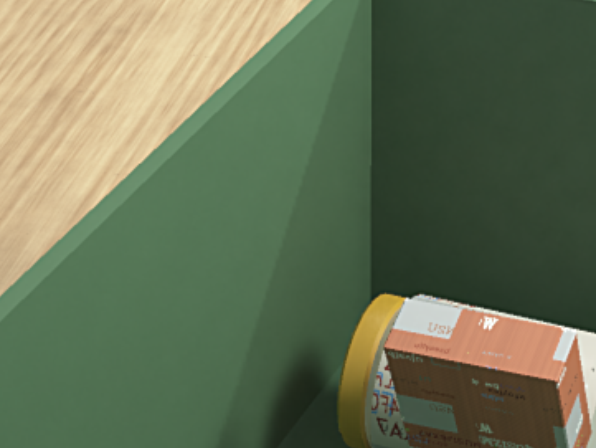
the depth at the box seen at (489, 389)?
980 millimeters from the camera.
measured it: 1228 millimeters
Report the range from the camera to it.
It's 1228 millimeters away.
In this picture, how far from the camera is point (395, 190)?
It's 1475 millimeters away.
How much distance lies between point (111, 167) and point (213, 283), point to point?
I get 489 millimeters.
